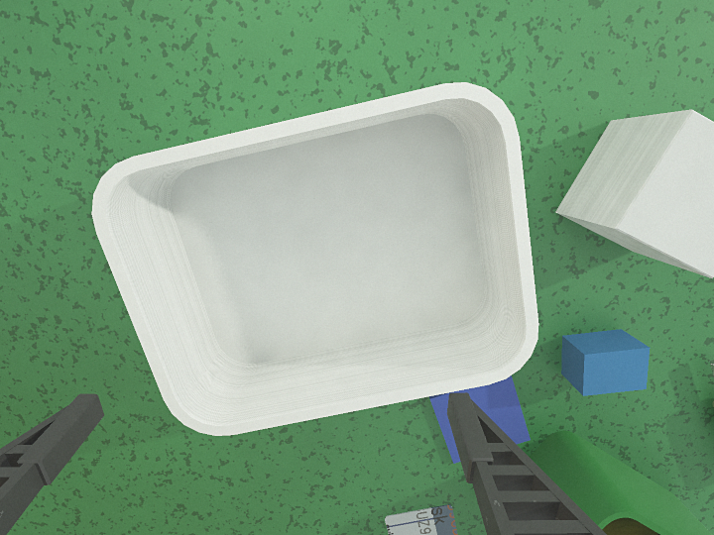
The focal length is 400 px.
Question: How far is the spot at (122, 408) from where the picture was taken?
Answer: Roughly 28.7 cm

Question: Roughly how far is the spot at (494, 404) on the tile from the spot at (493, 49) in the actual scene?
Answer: Roughly 23 cm

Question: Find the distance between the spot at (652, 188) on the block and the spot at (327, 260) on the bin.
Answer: Roughly 17.4 cm

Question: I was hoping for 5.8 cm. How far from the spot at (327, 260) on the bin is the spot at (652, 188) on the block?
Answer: Roughly 17.4 cm

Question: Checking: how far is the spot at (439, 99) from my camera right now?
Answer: Roughly 16.9 cm

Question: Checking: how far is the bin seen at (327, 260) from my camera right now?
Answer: Roughly 25.5 cm

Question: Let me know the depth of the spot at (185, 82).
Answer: Roughly 22.9 cm

